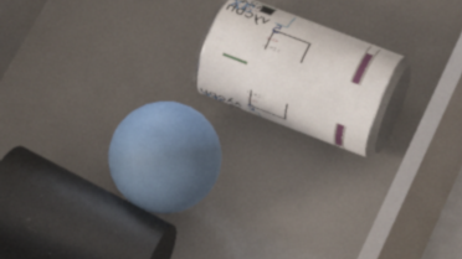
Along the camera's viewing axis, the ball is 1124 millimeters out.
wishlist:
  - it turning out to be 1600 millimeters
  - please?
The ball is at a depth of 1124 millimeters.
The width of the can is 64 millimeters.
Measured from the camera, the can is 1171 millimeters away.
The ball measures 64 millimeters across.
